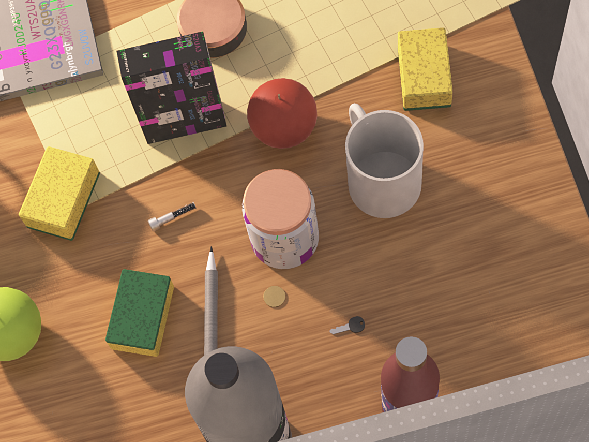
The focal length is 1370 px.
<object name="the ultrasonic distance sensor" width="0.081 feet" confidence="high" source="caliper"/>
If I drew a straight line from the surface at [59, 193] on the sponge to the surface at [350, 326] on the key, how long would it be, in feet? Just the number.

1.2

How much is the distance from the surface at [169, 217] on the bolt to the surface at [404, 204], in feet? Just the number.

0.9

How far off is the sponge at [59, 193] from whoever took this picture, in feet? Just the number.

5.3

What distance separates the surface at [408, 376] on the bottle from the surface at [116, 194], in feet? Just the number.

1.6

